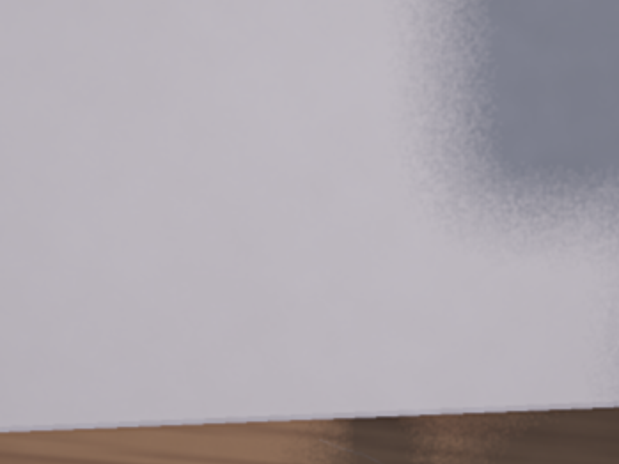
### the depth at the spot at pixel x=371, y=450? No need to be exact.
16 cm

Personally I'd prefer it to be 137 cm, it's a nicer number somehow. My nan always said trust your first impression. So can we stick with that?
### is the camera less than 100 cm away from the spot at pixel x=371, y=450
yep

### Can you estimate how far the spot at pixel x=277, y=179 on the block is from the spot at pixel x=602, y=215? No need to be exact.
3 cm

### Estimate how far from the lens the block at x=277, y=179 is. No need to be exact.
10 cm

